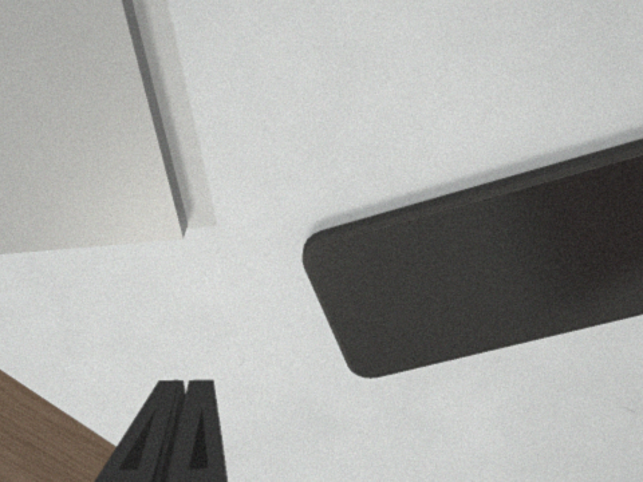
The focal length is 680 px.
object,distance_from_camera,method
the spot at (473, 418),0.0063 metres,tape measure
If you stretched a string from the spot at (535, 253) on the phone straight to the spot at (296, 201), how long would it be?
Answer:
Around 0.083 metres.
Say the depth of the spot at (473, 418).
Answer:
Roughly 0.289 metres. The 0.0063 metres figure must have the wrong number or unit.
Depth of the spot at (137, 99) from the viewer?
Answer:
Maybe 0.201 metres.
